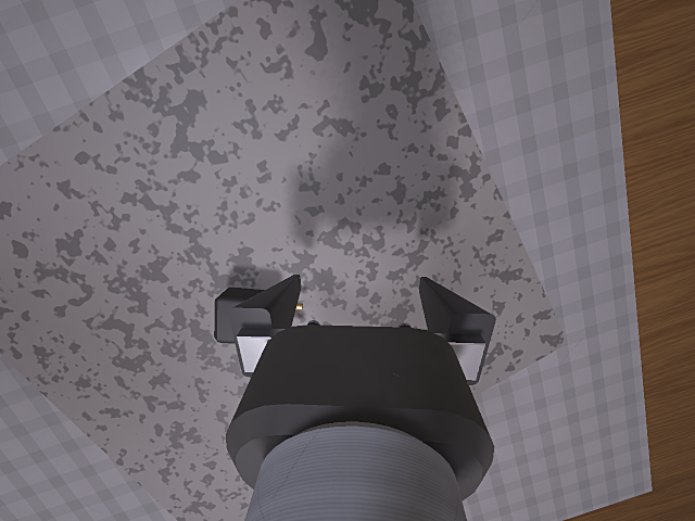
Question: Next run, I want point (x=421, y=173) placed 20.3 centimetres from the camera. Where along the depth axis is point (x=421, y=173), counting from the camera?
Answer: 18.5 centimetres.

